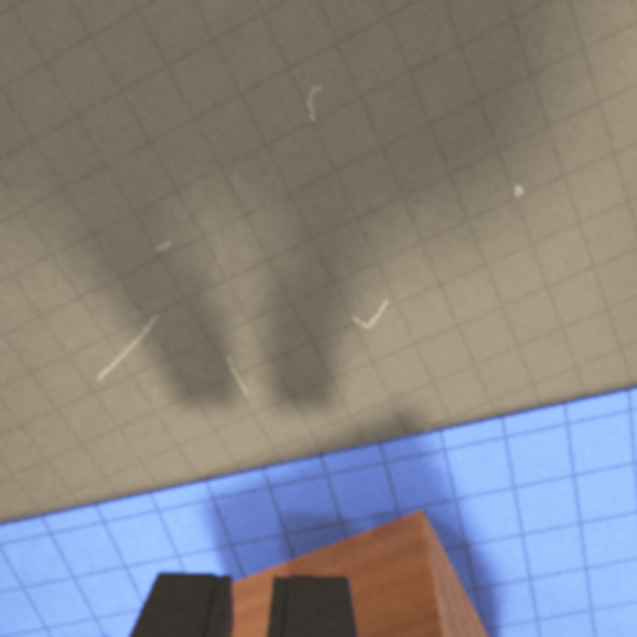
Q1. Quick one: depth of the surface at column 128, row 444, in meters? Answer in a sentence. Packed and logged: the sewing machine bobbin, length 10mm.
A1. It's about 0.145 metres away.

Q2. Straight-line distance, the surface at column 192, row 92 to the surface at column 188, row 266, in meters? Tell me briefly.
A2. ~0.028 metres

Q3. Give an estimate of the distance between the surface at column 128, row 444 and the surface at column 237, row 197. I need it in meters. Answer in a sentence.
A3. That's roughly 0.053 metres.

